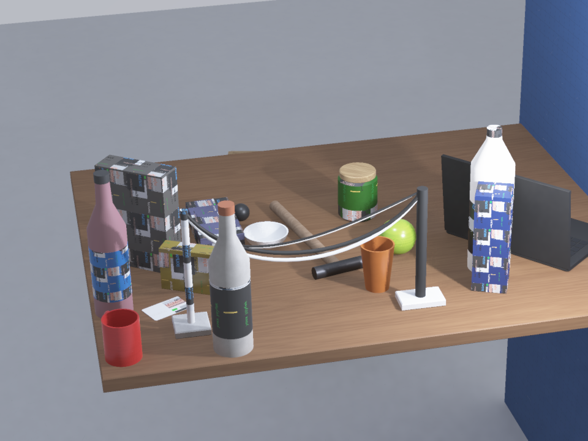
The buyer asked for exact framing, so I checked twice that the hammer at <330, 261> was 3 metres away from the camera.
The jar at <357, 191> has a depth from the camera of 3.17 metres.
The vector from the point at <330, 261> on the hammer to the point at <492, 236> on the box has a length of 0.37 metres.
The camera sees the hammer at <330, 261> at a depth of 3 metres.
